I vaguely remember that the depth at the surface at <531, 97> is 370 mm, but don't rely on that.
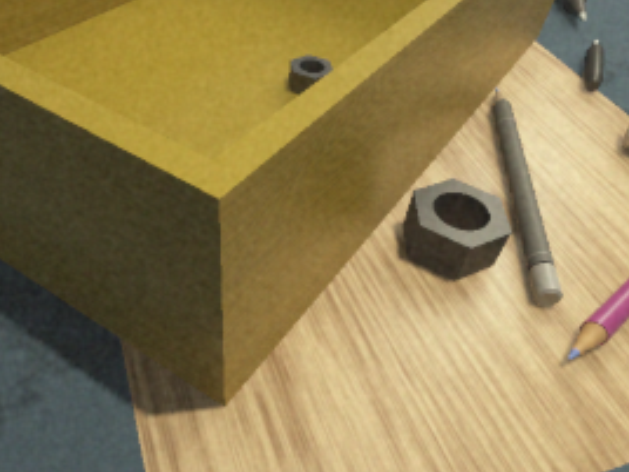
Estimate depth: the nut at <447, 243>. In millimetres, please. 184 mm
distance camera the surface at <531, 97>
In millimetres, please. 295 mm
